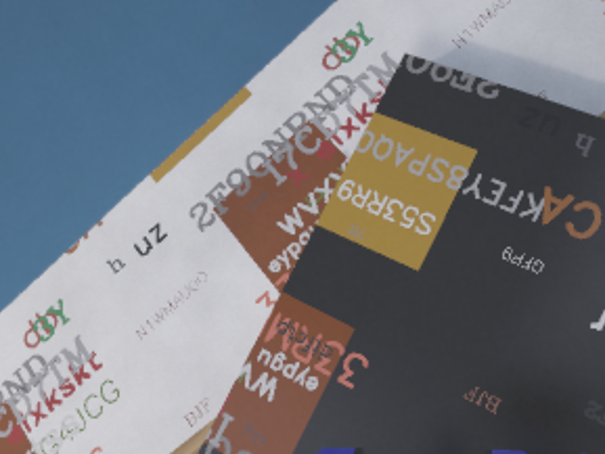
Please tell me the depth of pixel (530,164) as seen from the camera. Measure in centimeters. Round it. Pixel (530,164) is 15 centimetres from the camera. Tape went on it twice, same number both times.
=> 15
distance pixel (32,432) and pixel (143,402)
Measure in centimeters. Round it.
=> 4
